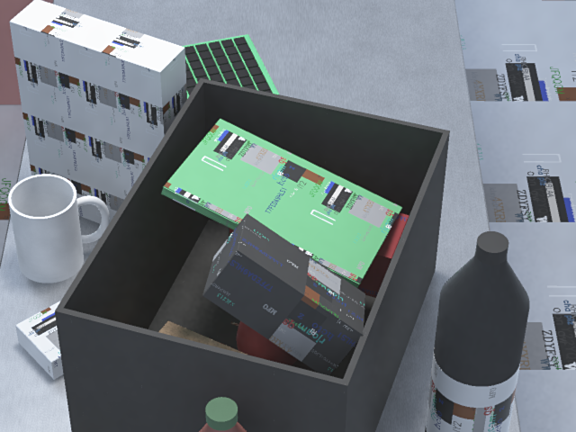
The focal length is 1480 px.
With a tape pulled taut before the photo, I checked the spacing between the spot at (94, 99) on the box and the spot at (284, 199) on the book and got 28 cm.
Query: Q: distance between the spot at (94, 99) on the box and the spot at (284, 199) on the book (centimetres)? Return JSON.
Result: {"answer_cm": 28}
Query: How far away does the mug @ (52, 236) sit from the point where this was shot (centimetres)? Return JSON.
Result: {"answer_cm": 174}
